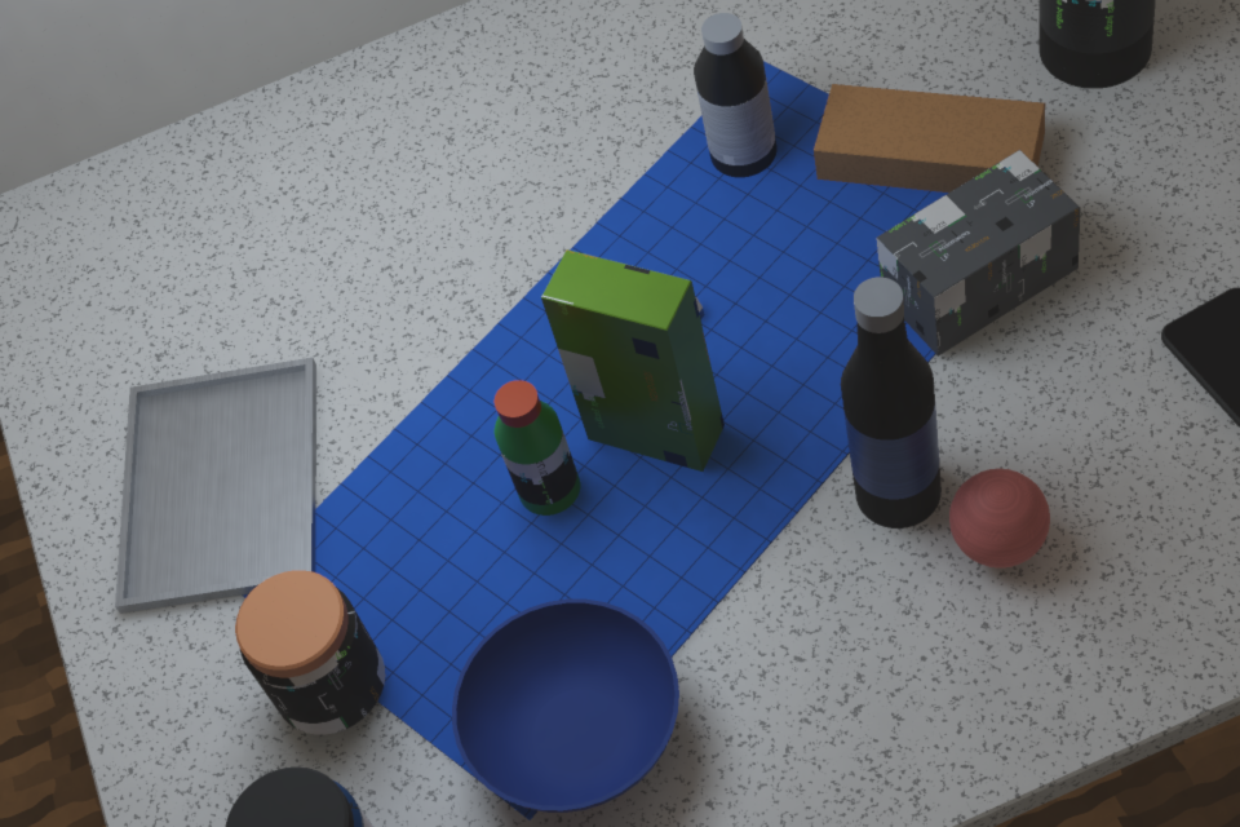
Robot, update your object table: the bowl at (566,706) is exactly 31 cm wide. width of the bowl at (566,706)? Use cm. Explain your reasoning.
True size ≈ 31.0 cm, as given
Answer: 31.0 cm
